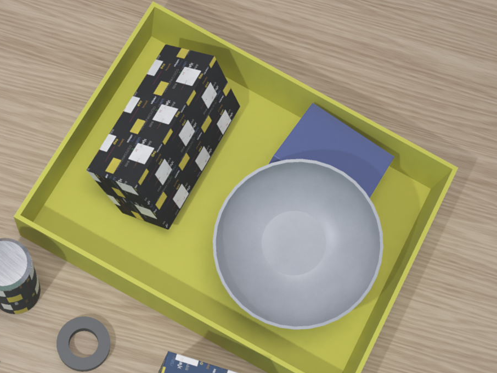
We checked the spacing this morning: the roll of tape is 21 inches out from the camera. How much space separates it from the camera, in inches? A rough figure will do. That's 21 inches.
